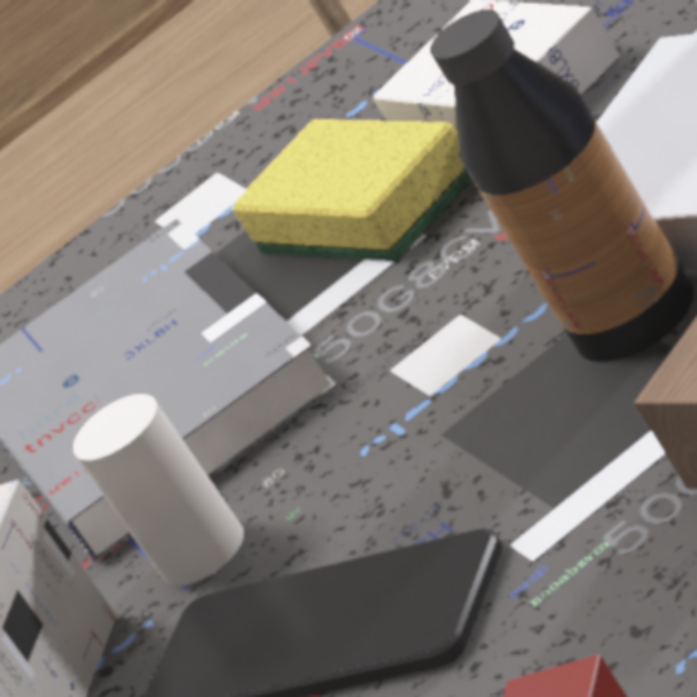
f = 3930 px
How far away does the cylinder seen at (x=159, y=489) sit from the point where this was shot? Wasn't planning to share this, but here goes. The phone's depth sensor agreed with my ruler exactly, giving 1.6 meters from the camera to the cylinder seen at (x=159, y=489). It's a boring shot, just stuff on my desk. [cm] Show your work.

Depth = 160.0 cm (as stated)
There's nothing to calculate: the depth is 160.0 cm.
